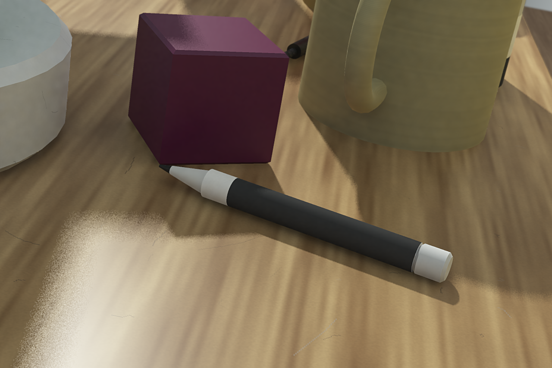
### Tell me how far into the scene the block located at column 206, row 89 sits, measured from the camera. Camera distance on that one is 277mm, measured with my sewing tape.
277mm

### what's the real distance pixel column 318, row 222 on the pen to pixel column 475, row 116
101mm

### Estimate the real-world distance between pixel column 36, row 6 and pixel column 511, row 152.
165mm

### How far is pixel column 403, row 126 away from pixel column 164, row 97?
87mm

